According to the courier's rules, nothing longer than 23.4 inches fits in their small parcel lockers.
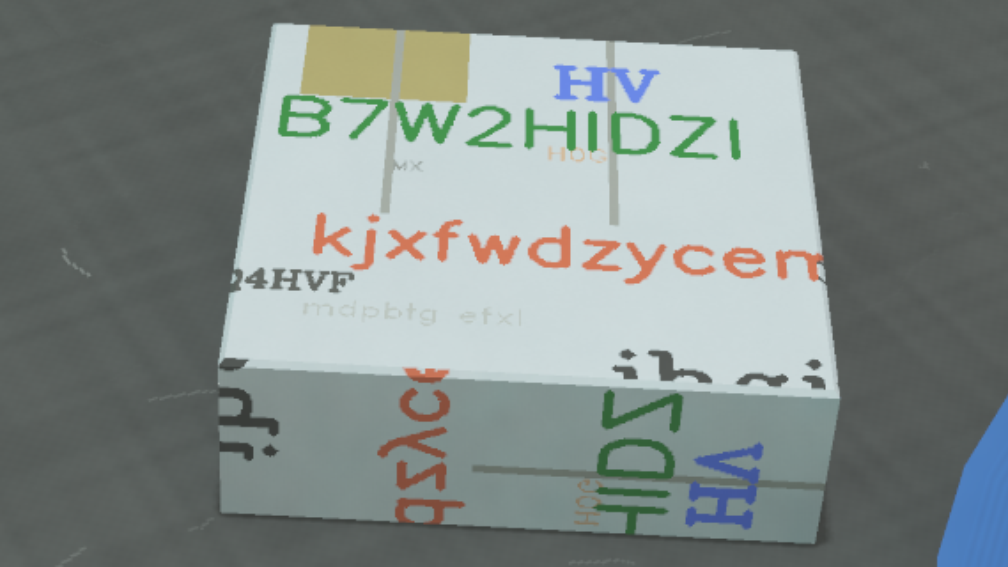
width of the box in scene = 3.2 inches
